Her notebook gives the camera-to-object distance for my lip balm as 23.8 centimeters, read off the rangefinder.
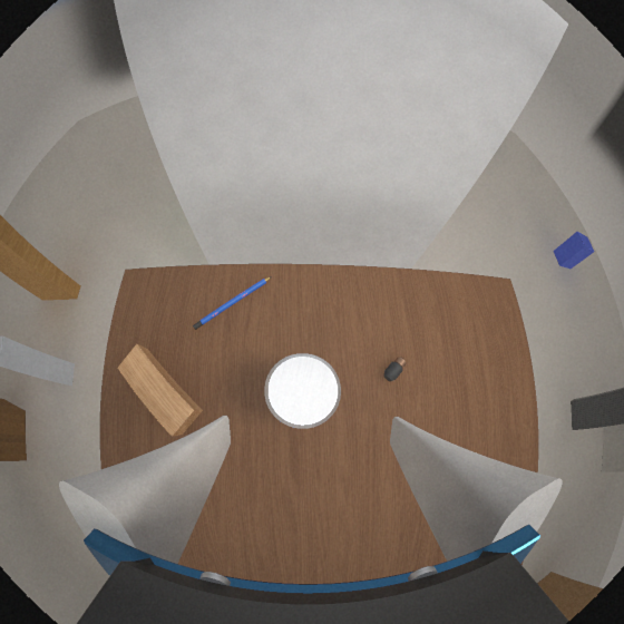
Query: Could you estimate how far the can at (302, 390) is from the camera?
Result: 22.8 centimeters
